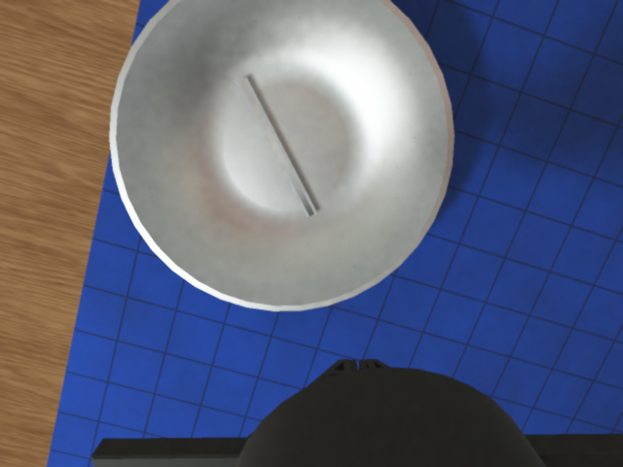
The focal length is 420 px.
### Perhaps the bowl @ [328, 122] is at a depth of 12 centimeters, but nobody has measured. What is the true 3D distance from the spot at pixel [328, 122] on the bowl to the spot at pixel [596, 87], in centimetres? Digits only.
15.1

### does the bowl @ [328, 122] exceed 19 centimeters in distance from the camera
Yes.

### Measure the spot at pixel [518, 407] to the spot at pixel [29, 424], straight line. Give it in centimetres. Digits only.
140

